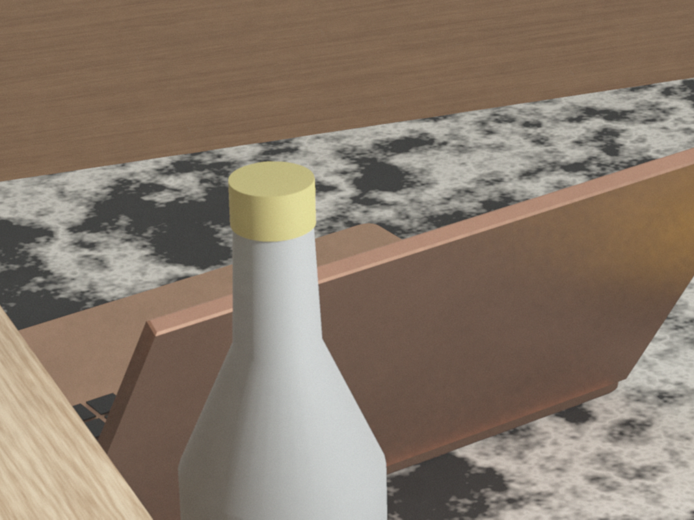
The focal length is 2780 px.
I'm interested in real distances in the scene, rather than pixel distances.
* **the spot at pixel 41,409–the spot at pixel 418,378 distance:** 44 cm.
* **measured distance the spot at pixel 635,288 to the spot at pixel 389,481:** 15 cm.
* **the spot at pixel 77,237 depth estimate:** 163 cm.
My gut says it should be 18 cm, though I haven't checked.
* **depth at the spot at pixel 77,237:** 163 cm.
